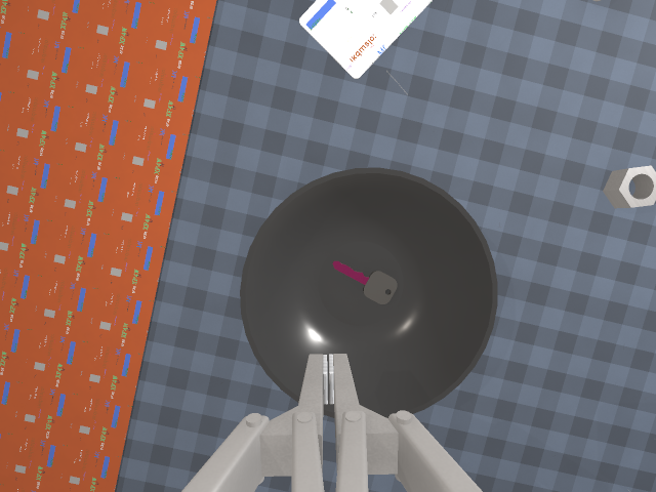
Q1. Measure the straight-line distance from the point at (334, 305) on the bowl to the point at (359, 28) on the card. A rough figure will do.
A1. 7 in

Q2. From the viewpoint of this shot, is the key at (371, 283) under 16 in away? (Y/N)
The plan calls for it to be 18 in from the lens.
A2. Y

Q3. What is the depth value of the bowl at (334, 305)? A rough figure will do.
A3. 10 in

